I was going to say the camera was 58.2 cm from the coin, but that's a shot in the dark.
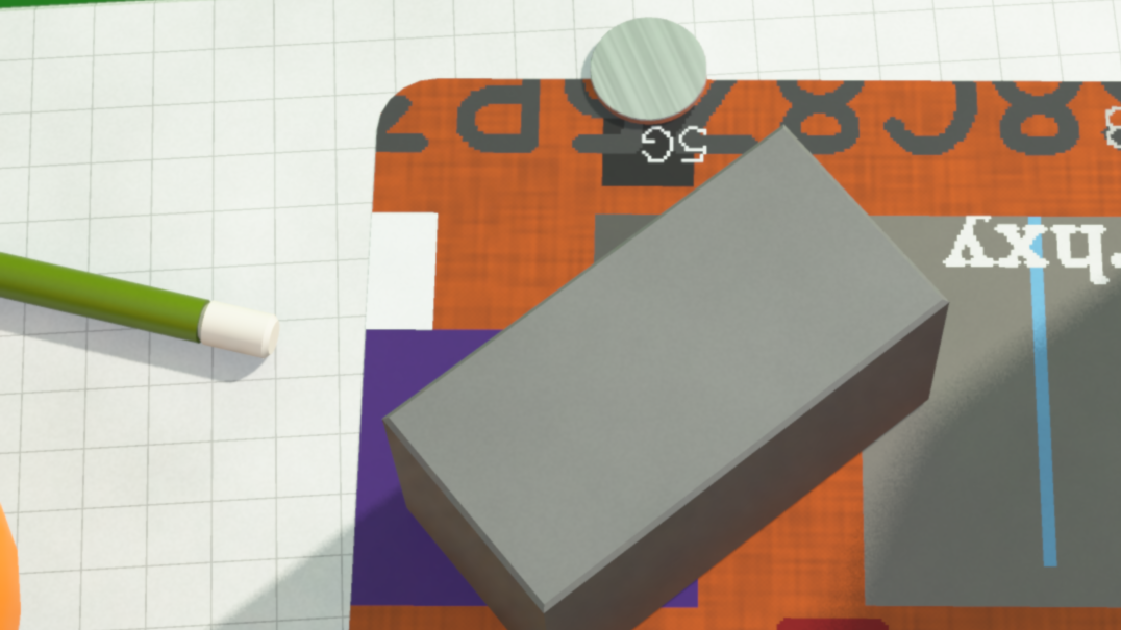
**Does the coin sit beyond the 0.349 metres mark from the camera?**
yes

